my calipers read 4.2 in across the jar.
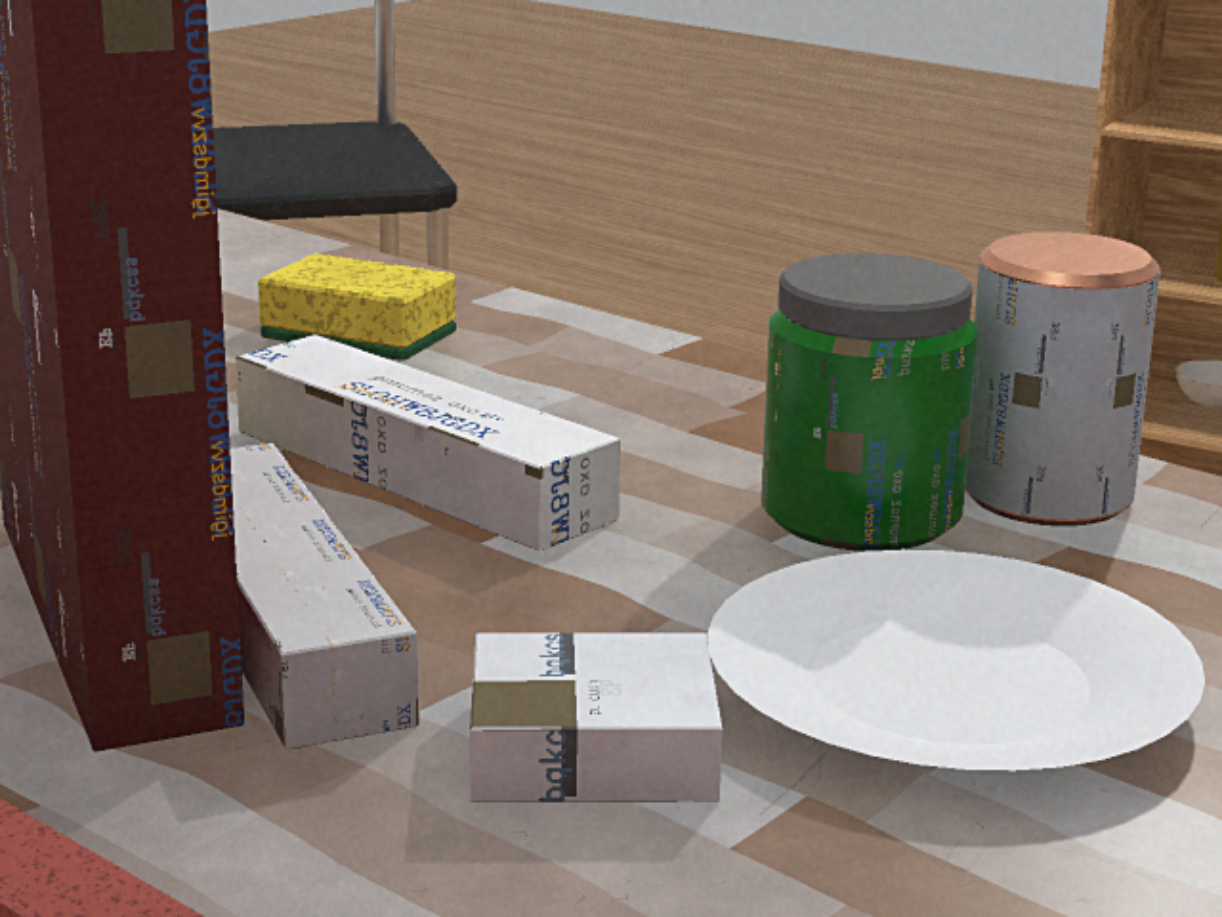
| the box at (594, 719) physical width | 4 in |
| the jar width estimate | 4.2 in |
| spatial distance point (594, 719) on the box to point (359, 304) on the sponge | 23.3 in |
